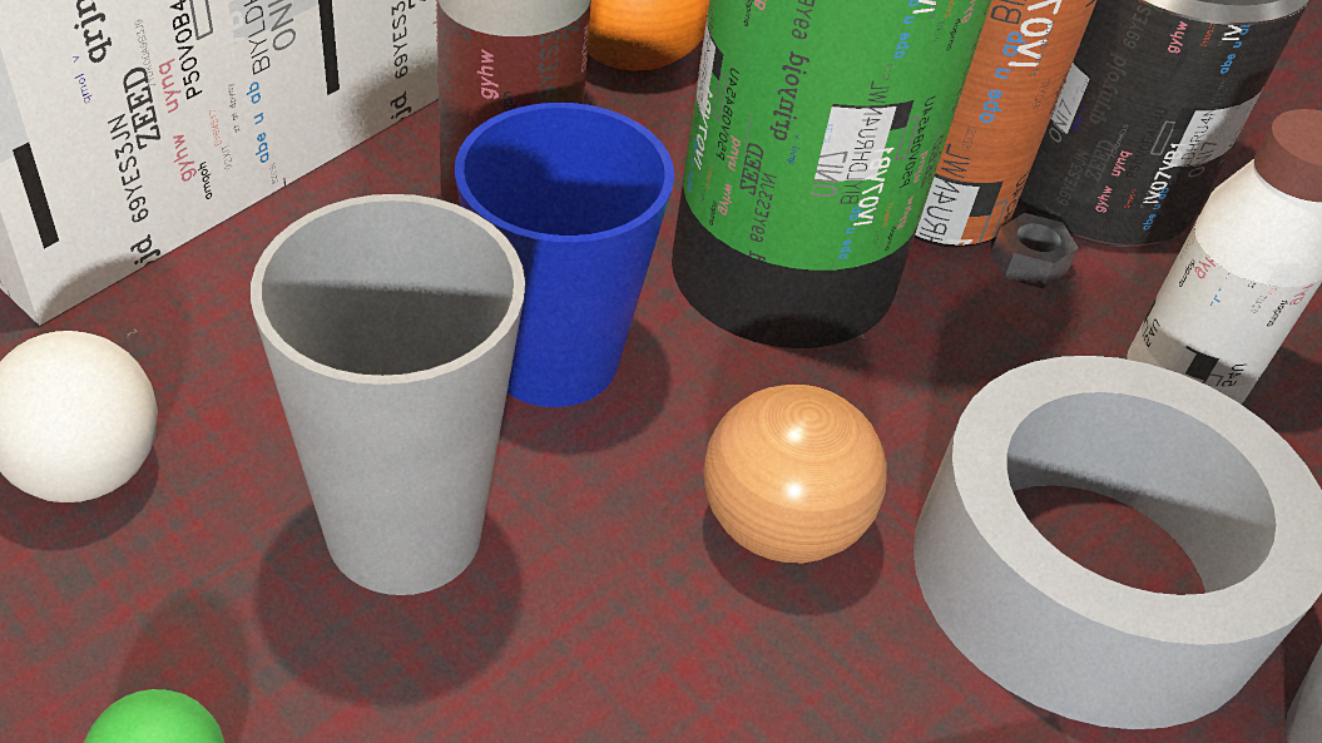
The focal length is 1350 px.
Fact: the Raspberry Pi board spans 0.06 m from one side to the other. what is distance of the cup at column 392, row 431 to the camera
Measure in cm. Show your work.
Actual span ≈ 6.6 cm
Opposite edges: (290, 425), (513, 355)
Span in pixels = sqrt((513 - 290)^2 + (425 - 355)^2) = 234 px
Depth = focal length * actual span / span in pixels = 1350 * 6.6 / 234 = 38.1 cm
